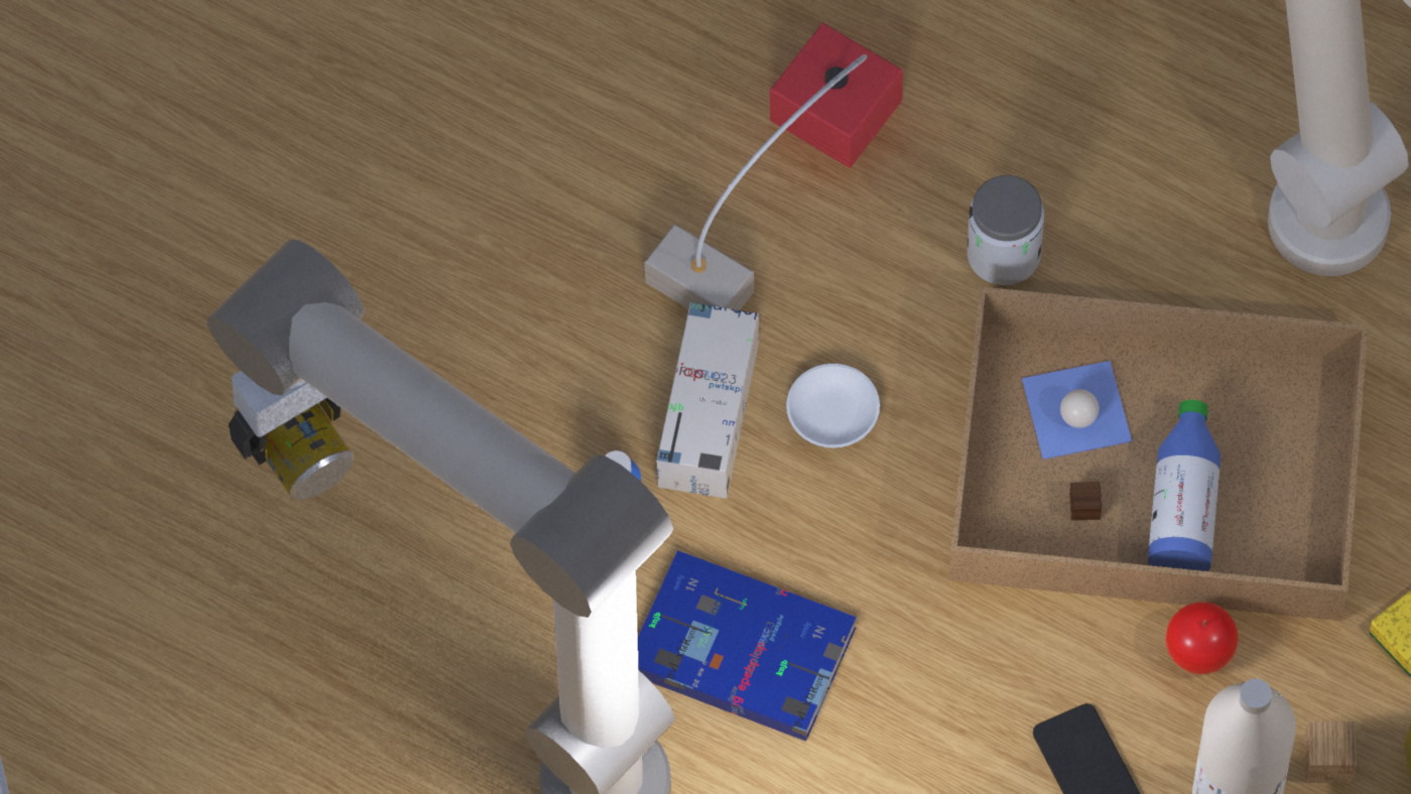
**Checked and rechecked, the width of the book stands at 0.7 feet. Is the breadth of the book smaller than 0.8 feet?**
Yes.

